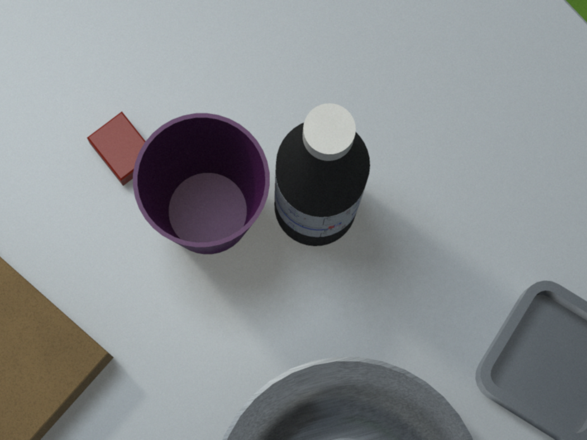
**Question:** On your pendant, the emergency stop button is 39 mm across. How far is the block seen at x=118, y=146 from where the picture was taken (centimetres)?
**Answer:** 104.7 cm

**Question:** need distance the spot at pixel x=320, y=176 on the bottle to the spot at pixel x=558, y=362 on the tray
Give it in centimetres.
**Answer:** 26.5 cm

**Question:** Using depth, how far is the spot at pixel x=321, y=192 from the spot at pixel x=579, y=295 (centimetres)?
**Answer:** 25.3 cm

